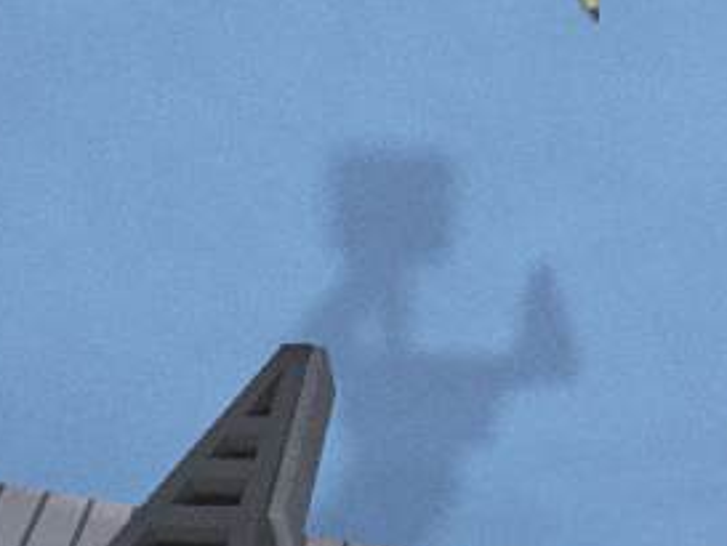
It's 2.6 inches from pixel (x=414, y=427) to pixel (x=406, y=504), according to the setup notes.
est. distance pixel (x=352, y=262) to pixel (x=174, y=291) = 3.1 inches.
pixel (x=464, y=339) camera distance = 16.4 inches.
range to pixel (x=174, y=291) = 16.7 inches.
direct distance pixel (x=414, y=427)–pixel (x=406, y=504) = 2.6 inches.
